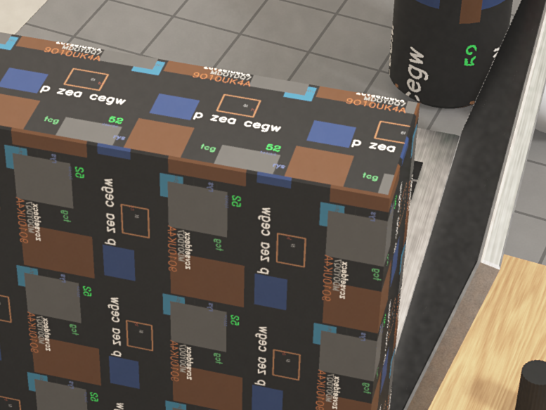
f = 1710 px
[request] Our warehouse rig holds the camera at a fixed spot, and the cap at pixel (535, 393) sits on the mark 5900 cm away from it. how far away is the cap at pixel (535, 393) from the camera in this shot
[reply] About 85.8 cm, going by the photo. Is 5900 cm a typo?
